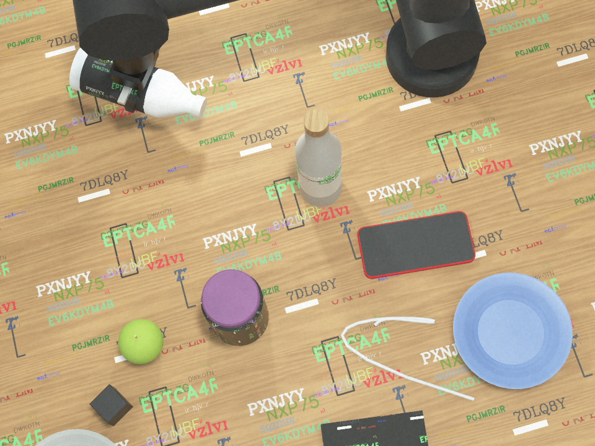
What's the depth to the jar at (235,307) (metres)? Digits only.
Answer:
1.227
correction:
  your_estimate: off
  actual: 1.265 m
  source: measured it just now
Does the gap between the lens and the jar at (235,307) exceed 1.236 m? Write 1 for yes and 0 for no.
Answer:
1
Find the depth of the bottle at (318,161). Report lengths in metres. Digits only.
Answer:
1.281
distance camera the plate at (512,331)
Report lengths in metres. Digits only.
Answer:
1.36
